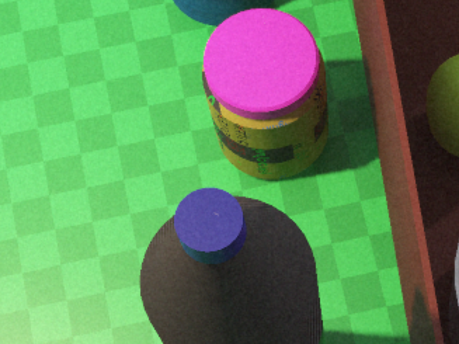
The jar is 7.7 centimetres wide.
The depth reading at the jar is 76.4 centimetres.
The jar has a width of 7.7 centimetres.
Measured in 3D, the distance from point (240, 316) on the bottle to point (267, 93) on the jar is 24.7 centimetres.
